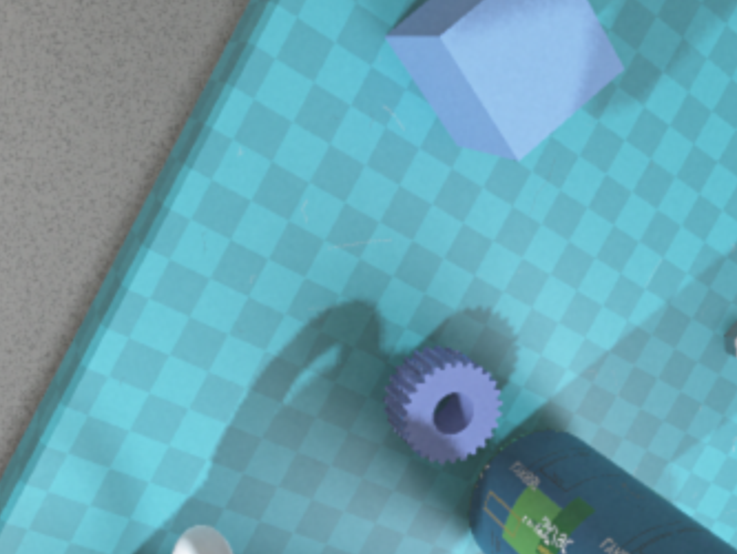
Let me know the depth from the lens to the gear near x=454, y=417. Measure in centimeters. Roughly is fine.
30 centimetres
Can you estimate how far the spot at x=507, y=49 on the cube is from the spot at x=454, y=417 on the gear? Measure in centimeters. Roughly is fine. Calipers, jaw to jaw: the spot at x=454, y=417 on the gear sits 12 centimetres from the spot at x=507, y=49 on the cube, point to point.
12 centimetres
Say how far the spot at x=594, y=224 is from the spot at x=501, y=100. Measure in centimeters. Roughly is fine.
8 centimetres
